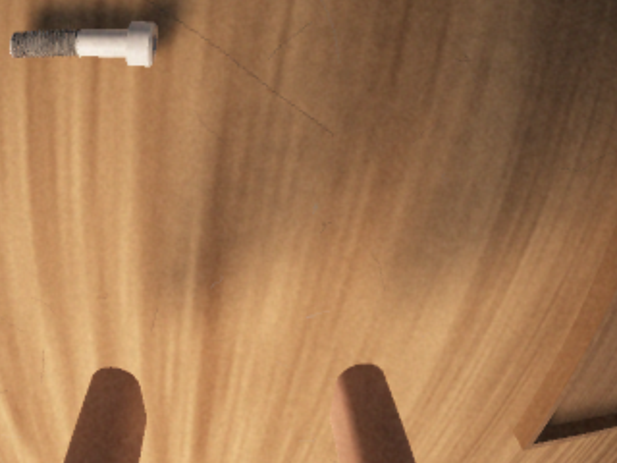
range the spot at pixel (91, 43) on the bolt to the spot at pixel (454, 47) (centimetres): 7.8
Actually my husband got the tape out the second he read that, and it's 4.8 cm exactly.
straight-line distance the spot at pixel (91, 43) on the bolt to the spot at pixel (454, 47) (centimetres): 4.8
